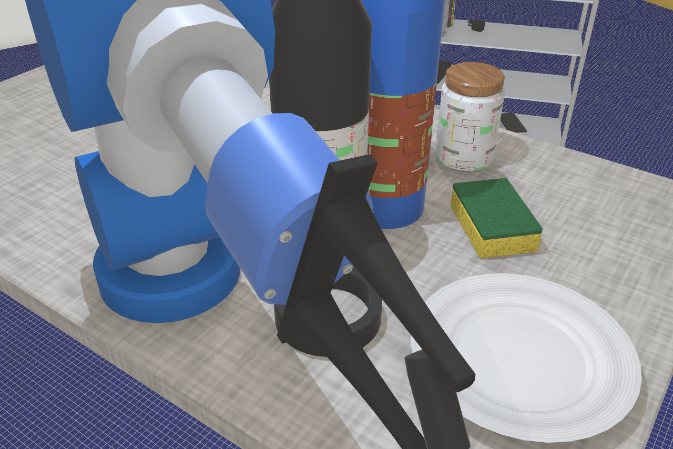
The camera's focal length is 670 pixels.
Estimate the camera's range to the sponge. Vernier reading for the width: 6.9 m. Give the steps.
6.9 m can't be right, so I'll go by the picture.
Physical size ≈ 6.9 cm
Edges: (466, 233), (523, 202)
Apparent size = √((523 − 466)² + (233 − 202)²) = 65 px
Distance from the camera = focal length × physical size / apparent size = 670 × 6.9 / 65 = 71.1 cm
